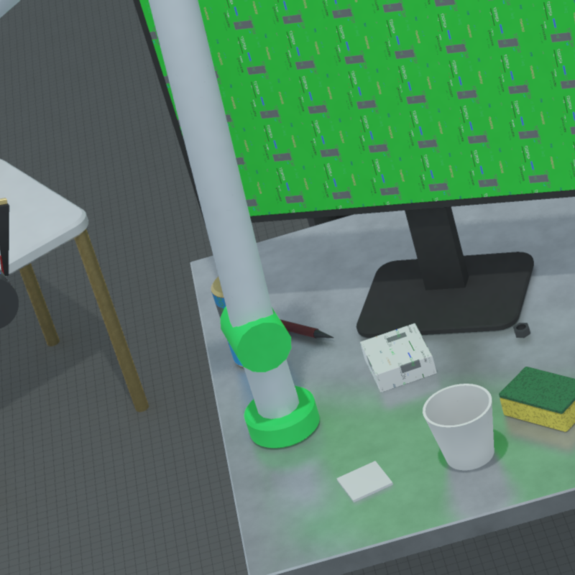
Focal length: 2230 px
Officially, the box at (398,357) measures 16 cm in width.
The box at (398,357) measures 16 cm across.
